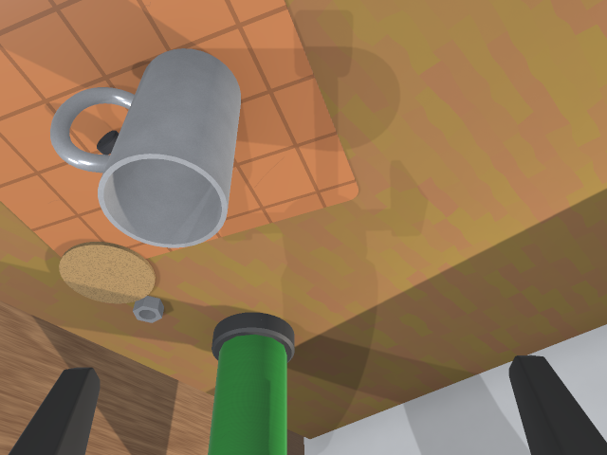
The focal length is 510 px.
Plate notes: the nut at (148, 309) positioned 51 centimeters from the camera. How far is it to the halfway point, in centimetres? Going by the figure you gave, it's 25.5 cm.
